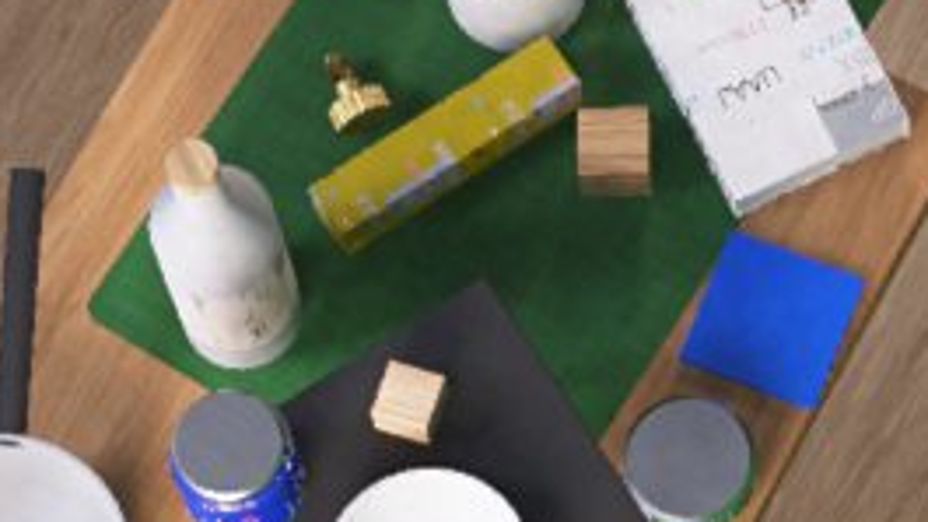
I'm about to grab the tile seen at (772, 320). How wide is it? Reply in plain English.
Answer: I'd say 0.3 ft.
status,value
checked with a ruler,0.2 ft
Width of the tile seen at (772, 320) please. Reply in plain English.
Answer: It's 0.2 ft.
